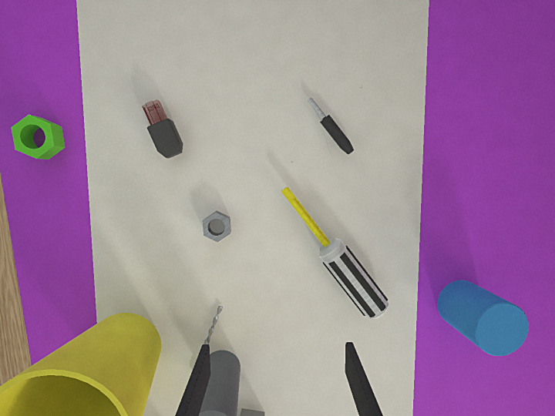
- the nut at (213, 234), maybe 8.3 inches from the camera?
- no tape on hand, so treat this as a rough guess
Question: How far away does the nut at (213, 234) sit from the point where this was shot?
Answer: About 9.8 inches.

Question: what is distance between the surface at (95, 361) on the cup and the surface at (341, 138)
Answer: My estimate is 8.1 inches.

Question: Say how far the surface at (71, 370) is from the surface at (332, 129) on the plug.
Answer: Estimated: 8.3 inches.

